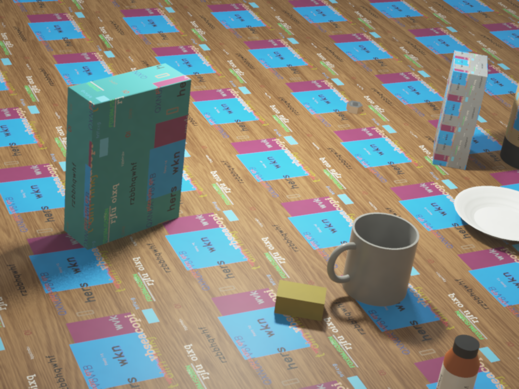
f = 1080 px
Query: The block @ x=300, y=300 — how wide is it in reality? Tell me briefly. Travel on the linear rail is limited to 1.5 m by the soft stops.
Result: Something like 0.06 m.
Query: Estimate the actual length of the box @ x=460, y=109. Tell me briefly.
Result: Roughly 0.2 m.
